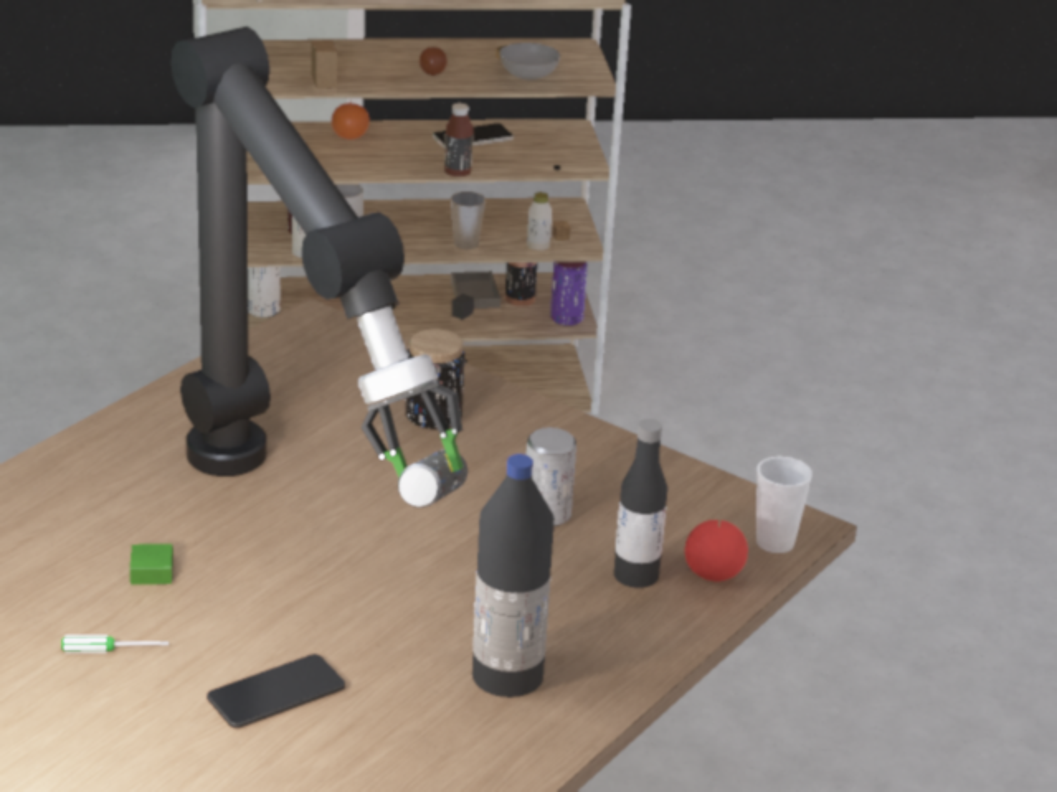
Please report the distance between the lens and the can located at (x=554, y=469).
9.6 ft
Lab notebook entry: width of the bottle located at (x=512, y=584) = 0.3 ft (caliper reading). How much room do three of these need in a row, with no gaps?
0.9 ft
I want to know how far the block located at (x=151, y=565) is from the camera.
10.1 ft
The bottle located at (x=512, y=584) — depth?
9.3 ft
